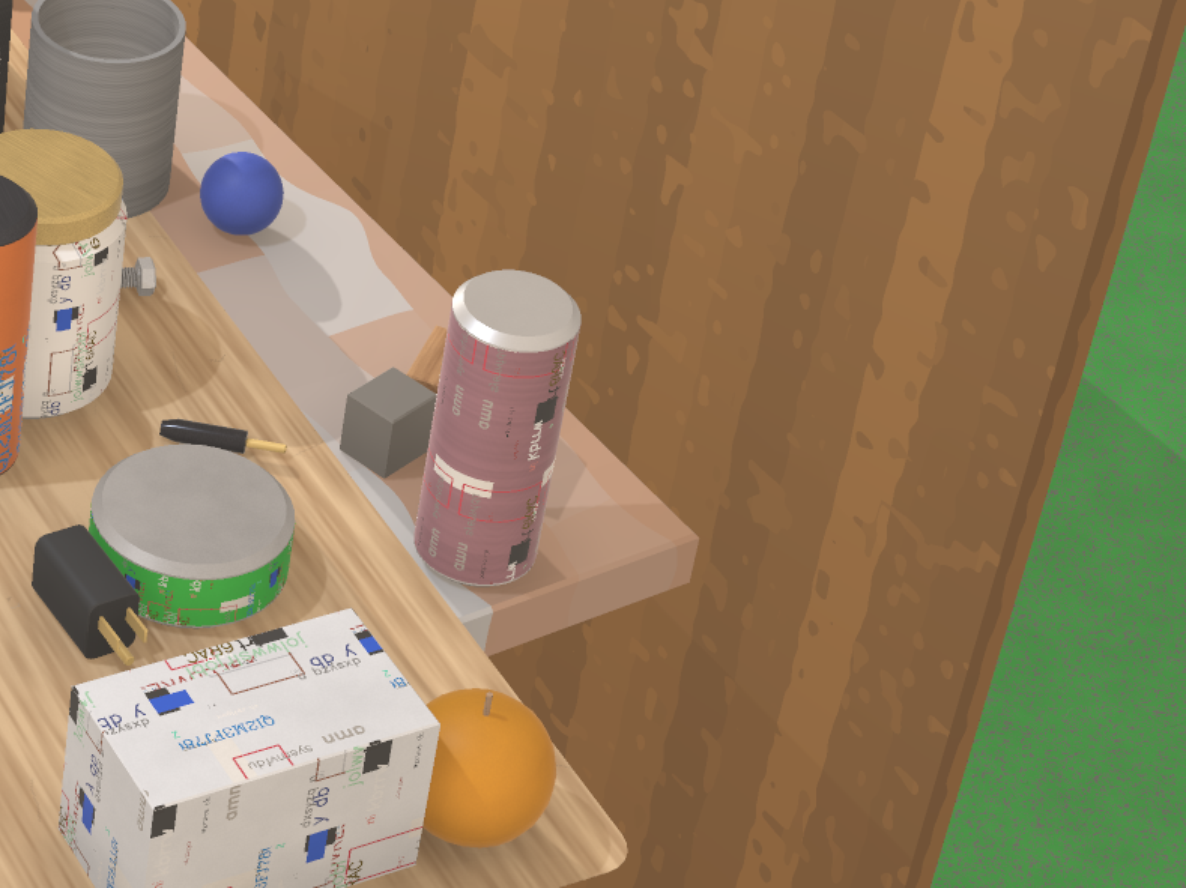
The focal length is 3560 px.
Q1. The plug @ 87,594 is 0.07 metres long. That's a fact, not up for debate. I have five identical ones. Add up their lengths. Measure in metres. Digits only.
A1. 0.35

